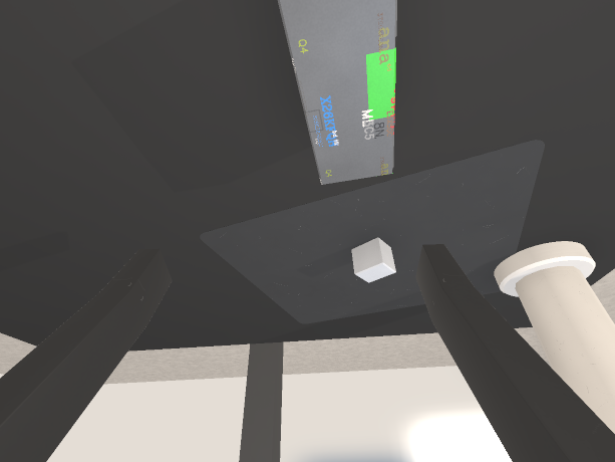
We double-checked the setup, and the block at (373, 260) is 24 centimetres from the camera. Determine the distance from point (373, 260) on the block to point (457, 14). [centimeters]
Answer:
16.1
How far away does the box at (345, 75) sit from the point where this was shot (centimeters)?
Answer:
10
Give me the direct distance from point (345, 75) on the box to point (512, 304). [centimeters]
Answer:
38.1
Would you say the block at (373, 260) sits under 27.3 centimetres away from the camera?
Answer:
yep
